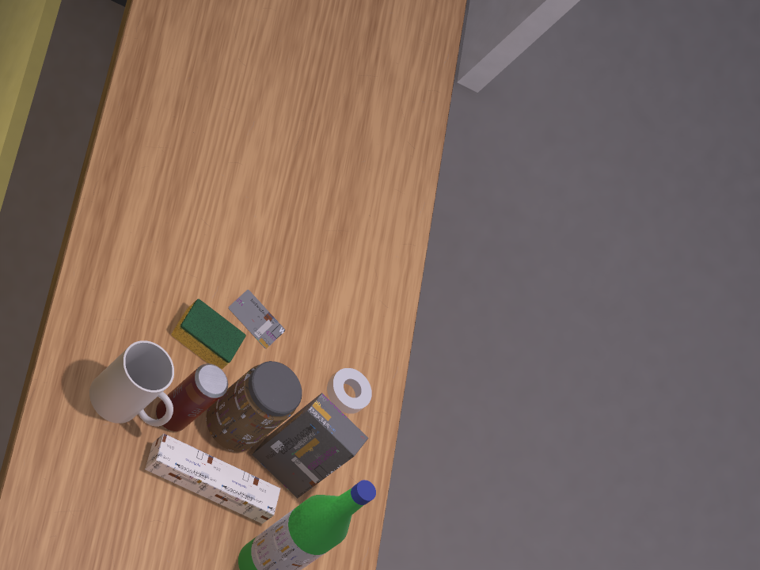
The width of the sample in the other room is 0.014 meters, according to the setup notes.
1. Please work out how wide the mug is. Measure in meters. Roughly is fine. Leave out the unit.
0.1
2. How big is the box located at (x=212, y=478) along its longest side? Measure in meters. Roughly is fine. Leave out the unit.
0.2
